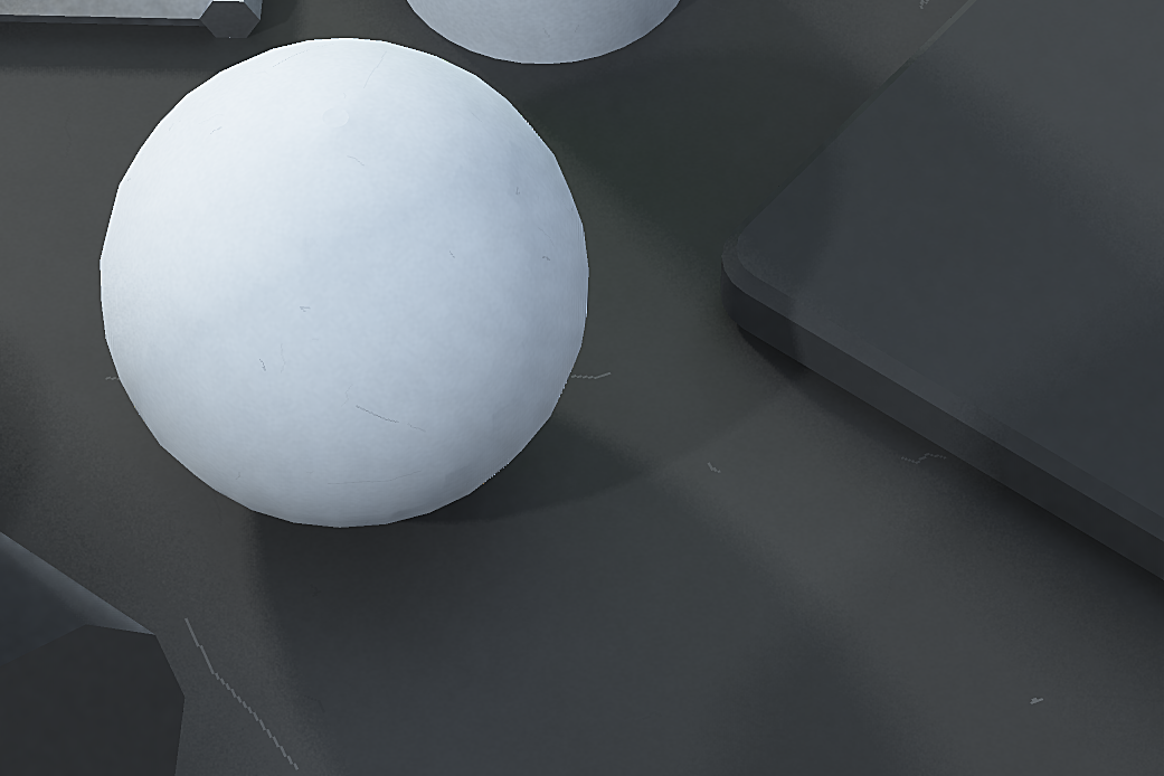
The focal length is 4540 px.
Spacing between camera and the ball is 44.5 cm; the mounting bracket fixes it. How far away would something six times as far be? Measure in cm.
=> 267 cm
